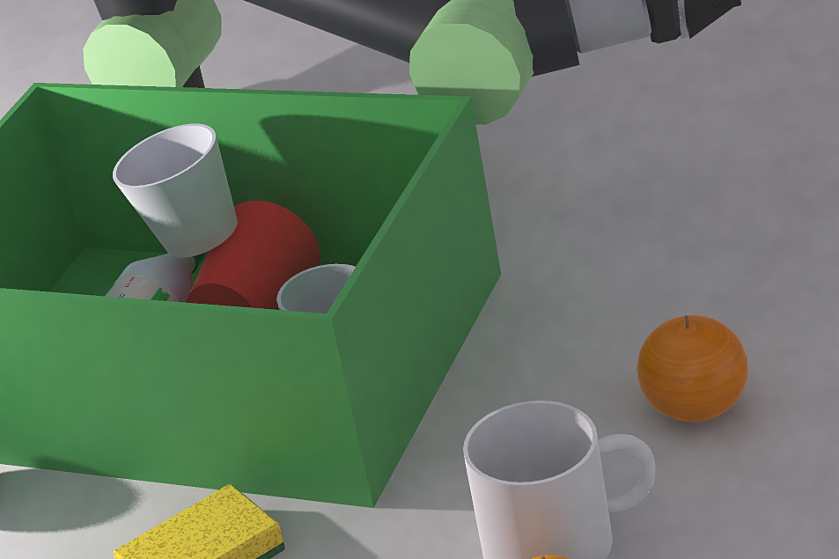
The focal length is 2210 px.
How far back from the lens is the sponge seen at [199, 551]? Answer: 157 cm.
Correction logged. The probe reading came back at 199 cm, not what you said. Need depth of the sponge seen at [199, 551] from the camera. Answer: 199 cm.
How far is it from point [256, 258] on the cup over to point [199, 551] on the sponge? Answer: 38 cm.
